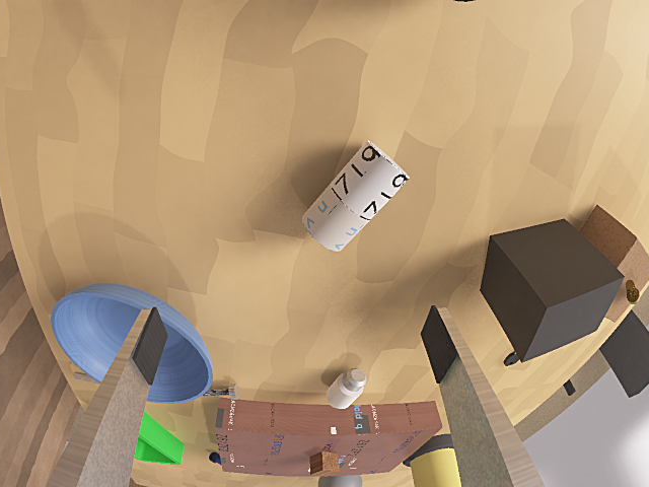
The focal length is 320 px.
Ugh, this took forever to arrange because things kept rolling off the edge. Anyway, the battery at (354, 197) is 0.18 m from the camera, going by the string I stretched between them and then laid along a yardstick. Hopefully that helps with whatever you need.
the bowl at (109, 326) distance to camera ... 0.26 m
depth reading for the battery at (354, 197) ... 0.18 m
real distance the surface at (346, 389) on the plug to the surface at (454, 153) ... 0.248 m
